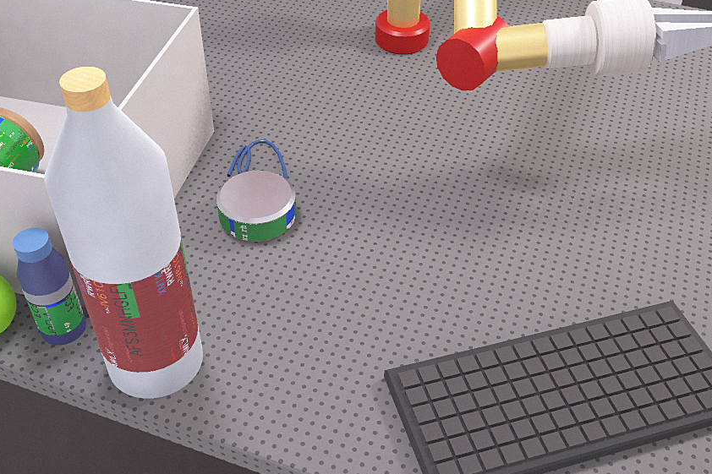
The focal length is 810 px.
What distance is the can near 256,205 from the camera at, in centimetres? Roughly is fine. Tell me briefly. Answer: Depth: 86 cm.
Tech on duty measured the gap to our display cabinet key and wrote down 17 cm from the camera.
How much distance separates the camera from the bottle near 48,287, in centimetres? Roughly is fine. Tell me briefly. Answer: Somewhere near 71 cm.
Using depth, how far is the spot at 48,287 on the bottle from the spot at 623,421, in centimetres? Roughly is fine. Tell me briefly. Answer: About 52 cm.
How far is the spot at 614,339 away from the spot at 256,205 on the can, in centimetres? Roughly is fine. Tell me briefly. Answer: 38 cm or so.
